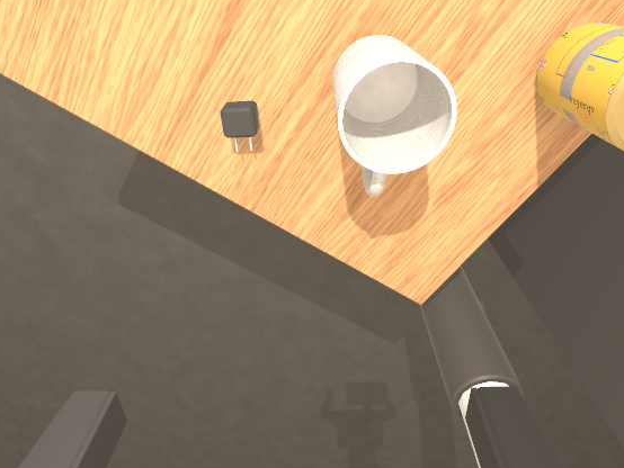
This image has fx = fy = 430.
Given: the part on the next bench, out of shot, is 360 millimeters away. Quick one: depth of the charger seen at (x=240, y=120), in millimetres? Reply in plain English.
In camera coordinates, the charger seen at (x=240, y=120) has a depth of 358 millimeters.
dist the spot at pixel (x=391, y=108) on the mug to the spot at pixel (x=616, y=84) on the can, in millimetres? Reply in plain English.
Measured in 3D, the distance from the spot at pixel (x=391, y=108) on the mug to the spot at pixel (x=616, y=84) on the can is 164 millimeters.
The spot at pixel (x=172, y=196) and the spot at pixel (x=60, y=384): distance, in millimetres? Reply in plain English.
The segment joining the spot at pixel (x=172, y=196) and the spot at pixel (x=60, y=384) has a length of 848 millimeters.
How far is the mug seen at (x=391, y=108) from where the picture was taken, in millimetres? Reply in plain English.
The depth of the mug seen at (x=391, y=108) is 374 millimeters.
